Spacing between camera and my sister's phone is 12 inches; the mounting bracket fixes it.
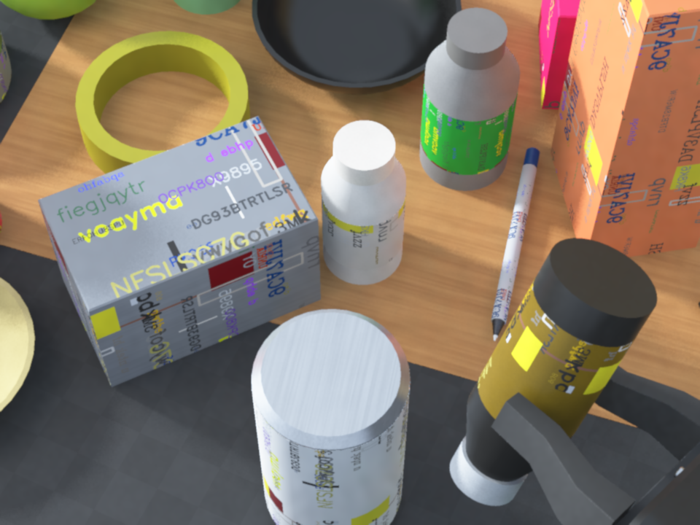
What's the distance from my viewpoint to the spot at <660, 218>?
29.1 inches.

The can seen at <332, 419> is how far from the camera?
22.9 inches.

